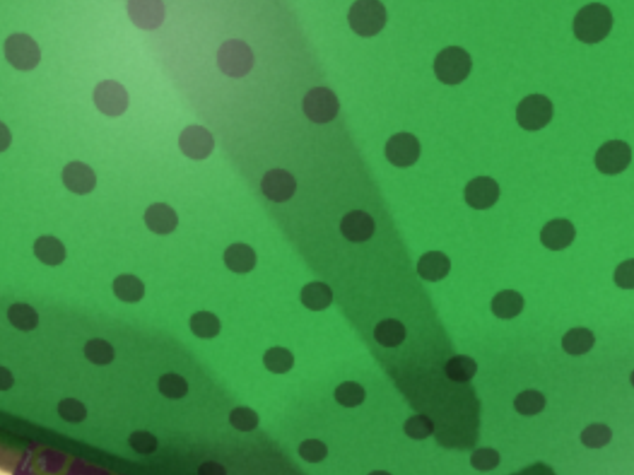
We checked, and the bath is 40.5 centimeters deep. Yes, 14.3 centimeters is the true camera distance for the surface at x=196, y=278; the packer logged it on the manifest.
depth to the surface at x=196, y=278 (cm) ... 14.3
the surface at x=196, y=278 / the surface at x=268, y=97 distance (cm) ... 3.6
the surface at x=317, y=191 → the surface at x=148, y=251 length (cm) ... 3.3
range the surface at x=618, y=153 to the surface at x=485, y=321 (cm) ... 3.7
